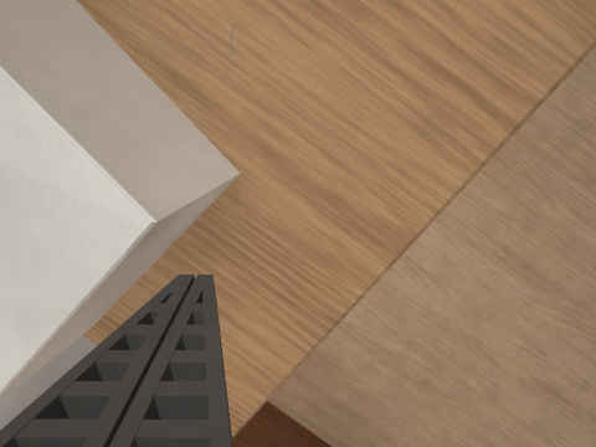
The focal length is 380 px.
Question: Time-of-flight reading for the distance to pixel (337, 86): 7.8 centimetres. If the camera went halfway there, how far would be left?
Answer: Going by the figure you gave, it's 3.9 centimetres.

